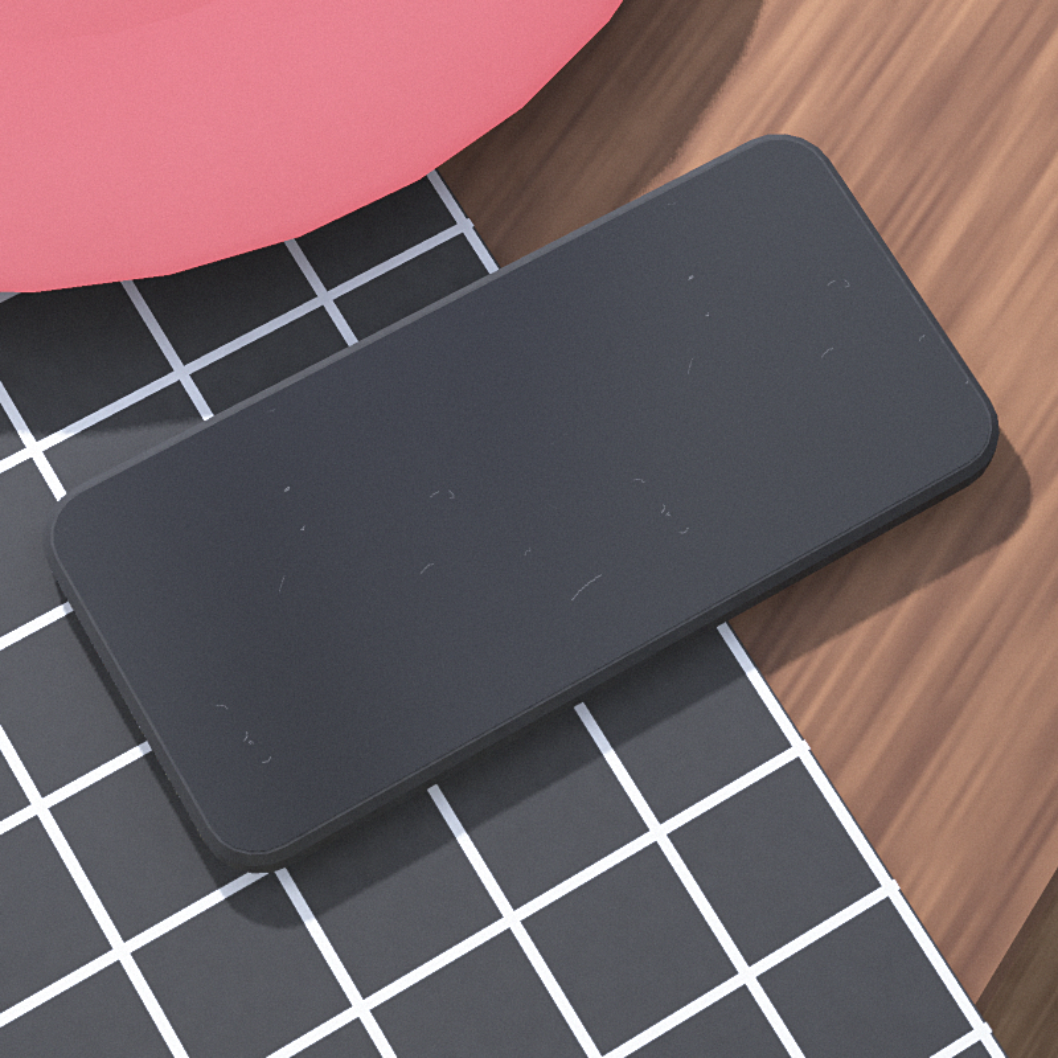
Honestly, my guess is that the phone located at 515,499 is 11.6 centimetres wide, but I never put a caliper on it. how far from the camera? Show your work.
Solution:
Physical span ≈ 7.2 cm
Opposite edges: (421, 309), (627, 676)
Apparent span = √((627 - 421)² + (676 - 309)²) = 421 px
Focal length ≈ 2980 px
Distance from the camera = focal length × physical span / apparent span = 2980 × 7.2 / 421 = 51.0 cm
